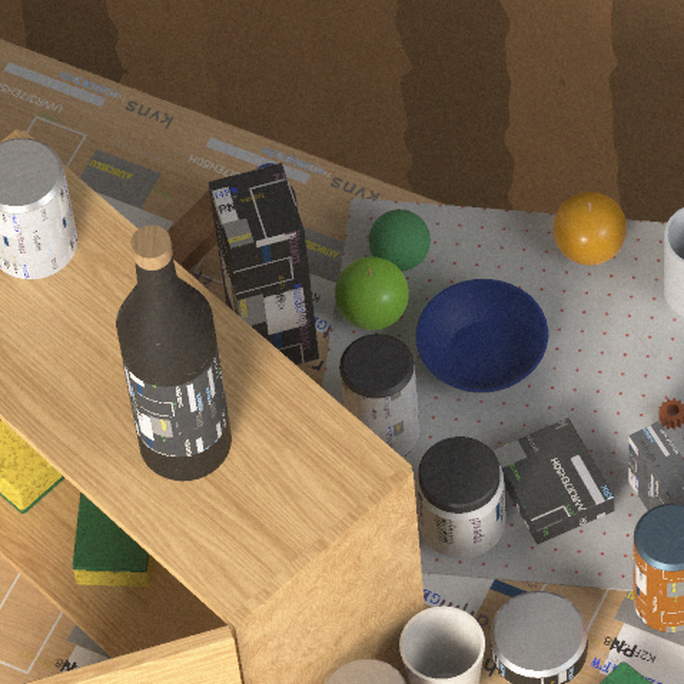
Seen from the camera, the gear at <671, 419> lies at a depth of 3.89 m.
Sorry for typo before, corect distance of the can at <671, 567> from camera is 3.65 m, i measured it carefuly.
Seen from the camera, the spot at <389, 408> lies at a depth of 3.77 m.
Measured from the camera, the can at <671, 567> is 3.65 m away.
